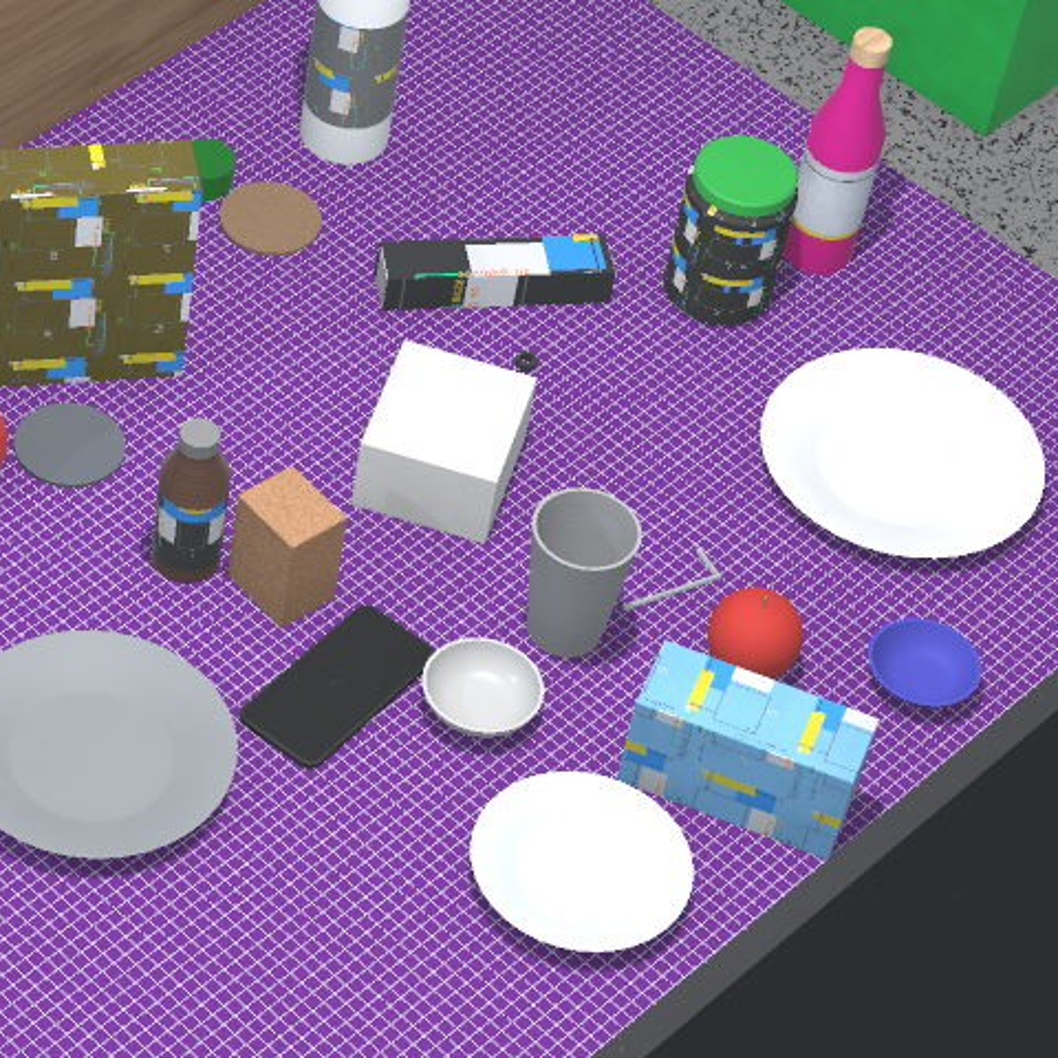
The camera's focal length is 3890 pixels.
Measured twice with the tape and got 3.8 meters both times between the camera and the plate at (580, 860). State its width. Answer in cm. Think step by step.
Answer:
Depth = 380.0 cm, as given
Endpoints: (476, 826), (685, 896)
Span in the image = sqrt((685 - 476)^2 + (896 - 826)^2) = 220 px
Real span = depth * span in the image / focal length = 380.0 * 220 / 3890 = 21.5 cm
